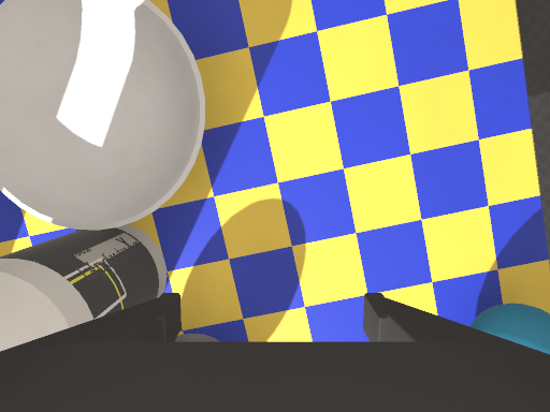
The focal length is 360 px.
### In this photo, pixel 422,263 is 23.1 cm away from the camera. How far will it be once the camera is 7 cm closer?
16.1 cm

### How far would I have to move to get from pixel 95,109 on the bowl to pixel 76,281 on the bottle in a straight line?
11.9 cm

